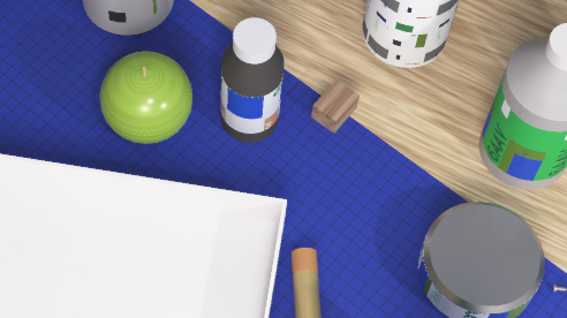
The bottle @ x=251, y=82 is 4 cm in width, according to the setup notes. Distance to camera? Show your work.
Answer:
Actual size: about 4.0 cm (as stated)
Endpoints: (221, 79), (281, 80)
Apparent size = sqrt((281 - 221)^2 + (80 - 79)^2) = 60 px
Focal length: about 1340 px
Distance from the camera = focal length * actual size / apparent size = 1340 * 4.0 / 60 = 89.3 cm
